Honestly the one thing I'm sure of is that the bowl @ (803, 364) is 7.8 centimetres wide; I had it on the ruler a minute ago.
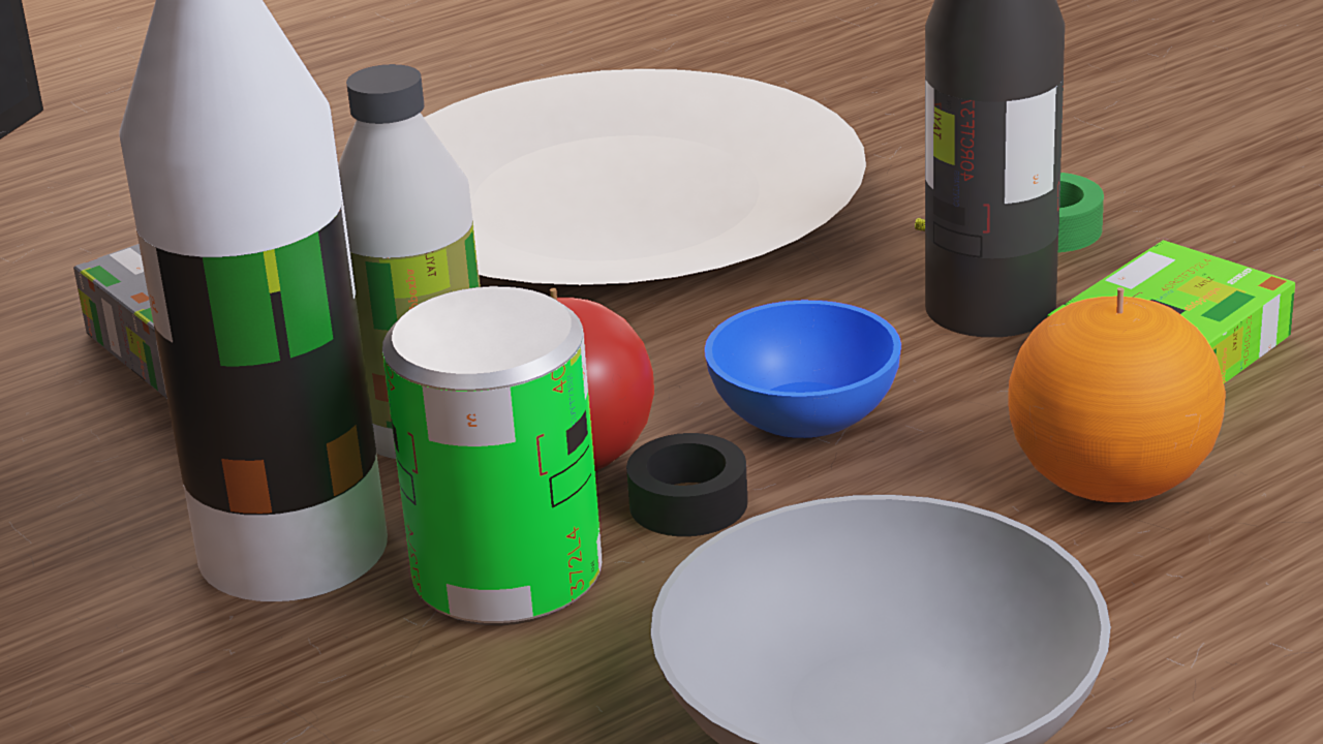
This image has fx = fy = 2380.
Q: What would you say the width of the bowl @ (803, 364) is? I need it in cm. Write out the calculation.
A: Actual size = 7.8 cm (from the question)
No estimate is needed, so the answer is 7.8 cm.
